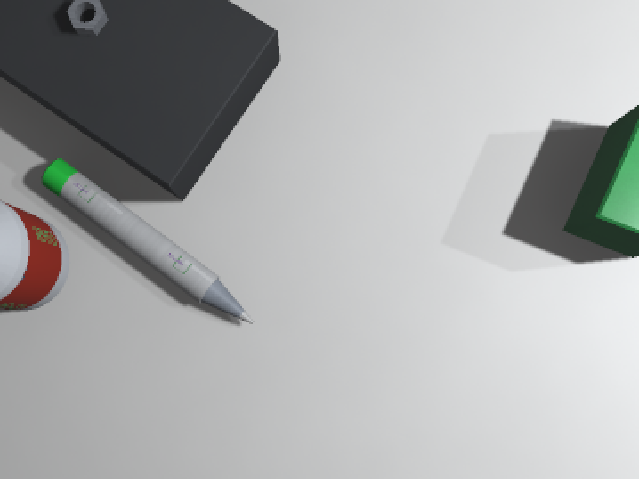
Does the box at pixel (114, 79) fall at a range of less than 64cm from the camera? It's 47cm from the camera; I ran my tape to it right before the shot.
Yes.

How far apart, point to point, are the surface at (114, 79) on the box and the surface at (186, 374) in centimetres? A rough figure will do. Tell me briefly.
The distance from the surface at (114, 79) on the box to the surface at (186, 374) is 19cm.

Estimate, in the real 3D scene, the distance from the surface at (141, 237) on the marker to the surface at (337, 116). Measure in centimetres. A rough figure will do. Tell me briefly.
The distance from the surface at (141, 237) on the marker to the surface at (337, 116) is 14cm.

